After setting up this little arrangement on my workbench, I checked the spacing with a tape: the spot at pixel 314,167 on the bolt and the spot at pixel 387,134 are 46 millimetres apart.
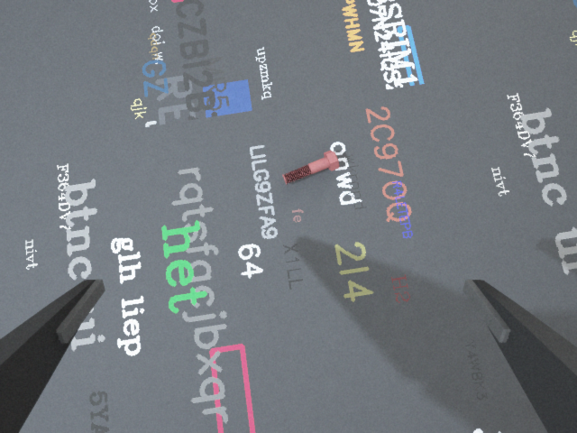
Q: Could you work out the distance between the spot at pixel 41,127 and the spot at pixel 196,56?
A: 96 millimetres
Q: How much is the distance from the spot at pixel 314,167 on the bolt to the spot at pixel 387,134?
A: 46 millimetres
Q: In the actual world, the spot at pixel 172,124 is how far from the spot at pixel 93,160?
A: 48 millimetres
